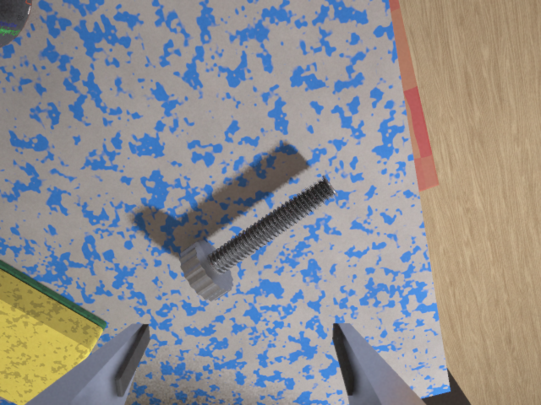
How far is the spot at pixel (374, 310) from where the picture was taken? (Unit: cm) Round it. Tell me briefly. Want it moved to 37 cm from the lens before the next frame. Maybe 27 cm.
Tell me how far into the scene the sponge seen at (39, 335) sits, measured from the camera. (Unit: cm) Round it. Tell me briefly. Roughly 23 cm from the viewpoint.
